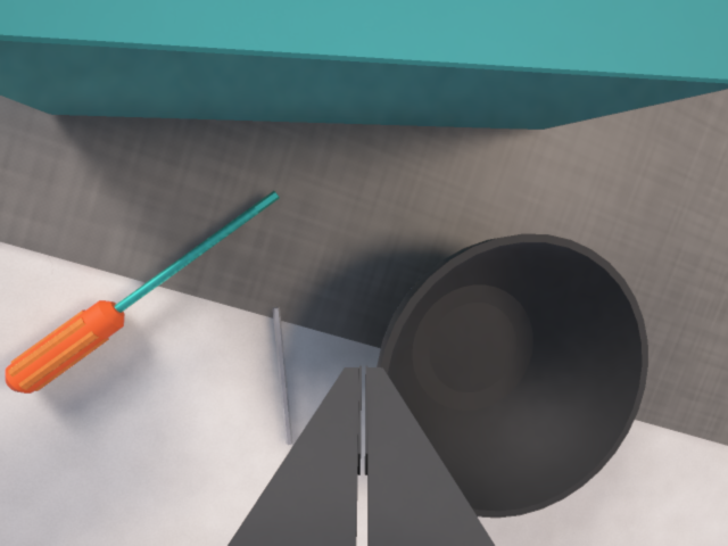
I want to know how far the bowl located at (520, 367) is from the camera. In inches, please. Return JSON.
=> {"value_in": 9.2}
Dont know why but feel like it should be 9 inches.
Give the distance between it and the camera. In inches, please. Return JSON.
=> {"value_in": 9.2}
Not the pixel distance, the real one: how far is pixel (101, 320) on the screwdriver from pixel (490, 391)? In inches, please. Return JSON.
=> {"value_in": 6.6}
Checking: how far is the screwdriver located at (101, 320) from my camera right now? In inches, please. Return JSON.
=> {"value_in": 7.1}
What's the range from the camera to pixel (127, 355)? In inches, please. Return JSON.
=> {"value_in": 7.8}
